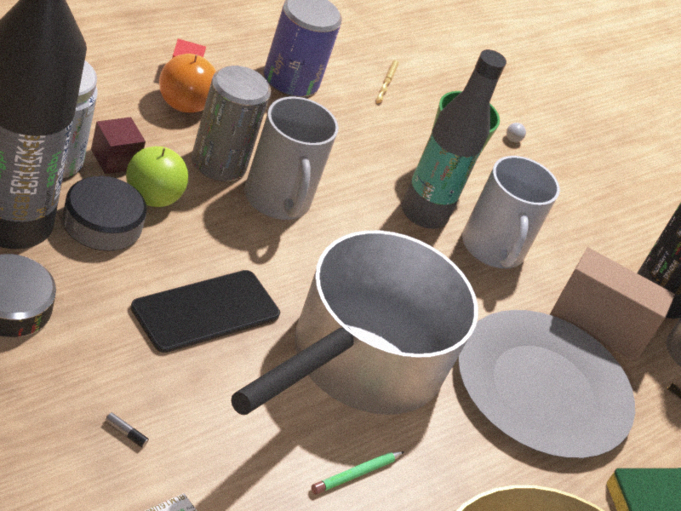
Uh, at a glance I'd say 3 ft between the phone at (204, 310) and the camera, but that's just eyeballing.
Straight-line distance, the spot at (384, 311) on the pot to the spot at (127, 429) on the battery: 1 ft.
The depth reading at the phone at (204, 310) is 5 ft.
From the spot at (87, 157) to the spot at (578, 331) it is 2 ft.
